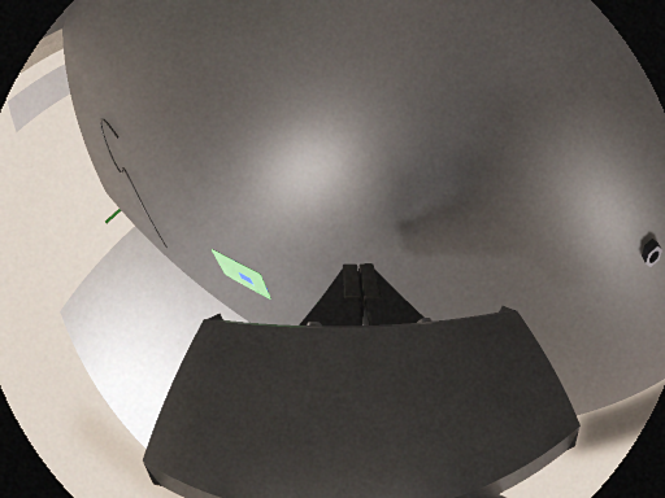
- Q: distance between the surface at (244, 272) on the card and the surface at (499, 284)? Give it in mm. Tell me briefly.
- The distance is about 248 mm.
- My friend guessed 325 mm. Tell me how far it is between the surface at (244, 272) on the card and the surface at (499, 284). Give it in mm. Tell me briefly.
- I'd say 248 mm.
